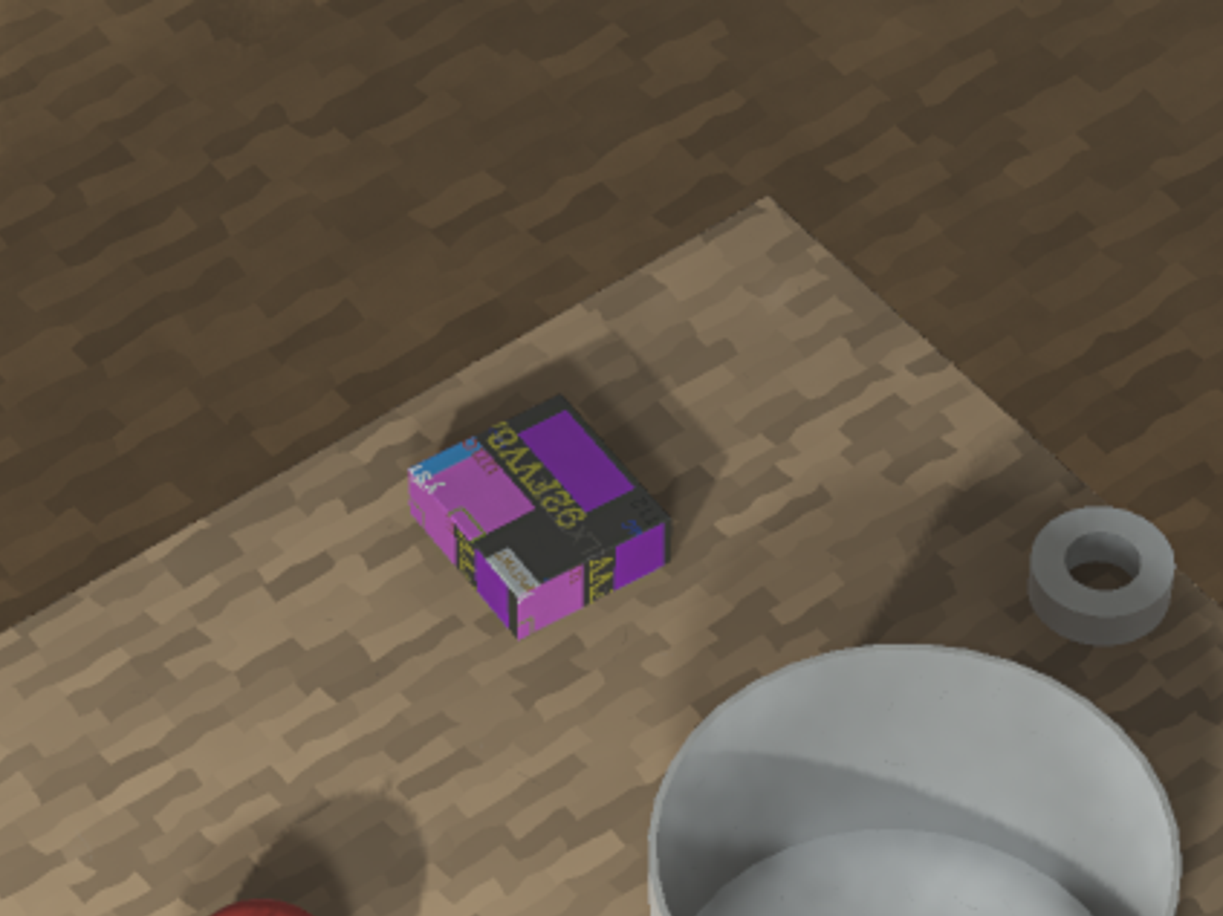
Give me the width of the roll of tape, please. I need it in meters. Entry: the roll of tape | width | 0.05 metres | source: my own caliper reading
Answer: 0.05
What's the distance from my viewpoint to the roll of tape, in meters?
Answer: 1.82
